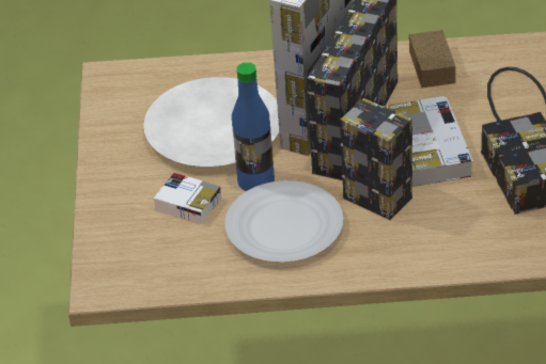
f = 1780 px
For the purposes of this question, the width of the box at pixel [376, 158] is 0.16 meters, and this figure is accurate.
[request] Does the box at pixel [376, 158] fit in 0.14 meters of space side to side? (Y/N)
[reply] N
